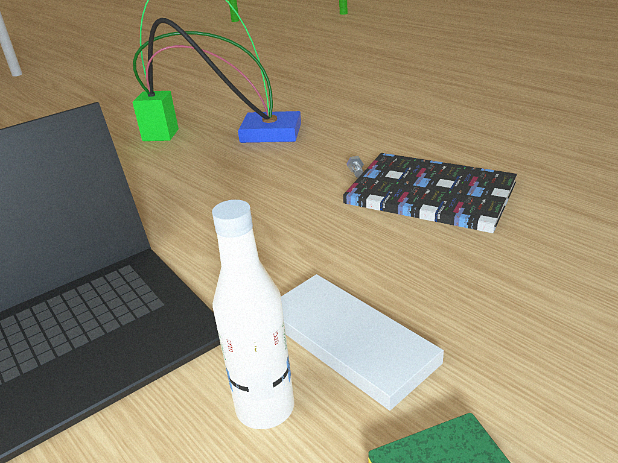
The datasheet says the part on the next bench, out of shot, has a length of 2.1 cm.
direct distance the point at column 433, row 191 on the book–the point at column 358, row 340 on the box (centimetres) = 34.9
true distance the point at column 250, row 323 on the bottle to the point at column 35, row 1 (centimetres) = 270.3
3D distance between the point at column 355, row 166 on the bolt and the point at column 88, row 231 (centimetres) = 43.7
